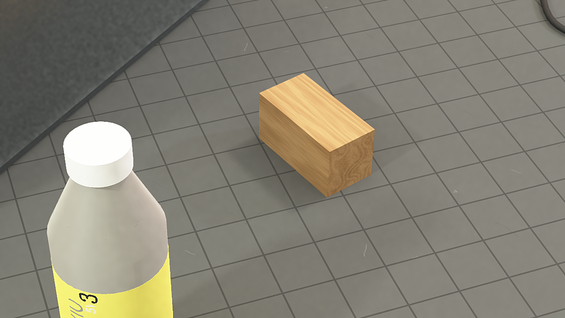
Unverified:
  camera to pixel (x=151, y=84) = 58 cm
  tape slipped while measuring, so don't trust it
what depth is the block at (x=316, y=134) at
around 72.8 cm
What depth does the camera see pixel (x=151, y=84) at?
around 82.7 cm
